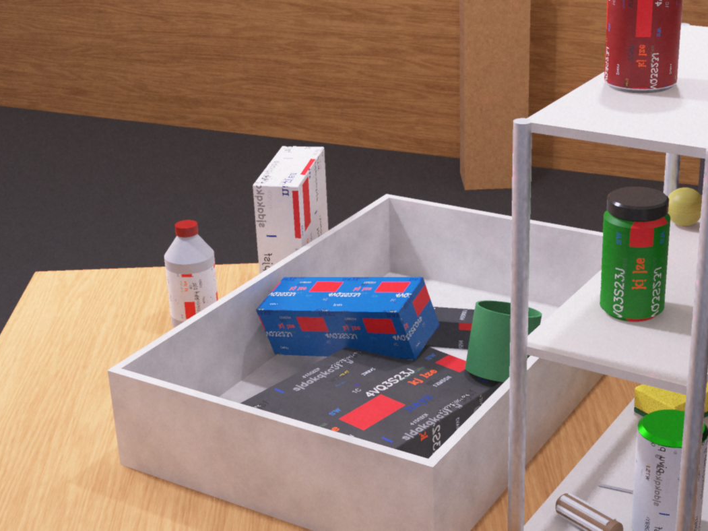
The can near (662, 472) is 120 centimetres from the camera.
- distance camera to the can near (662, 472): 120 centimetres
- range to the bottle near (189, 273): 170.7 centimetres
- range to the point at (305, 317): 154.4 centimetres
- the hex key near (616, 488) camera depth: 133.3 centimetres
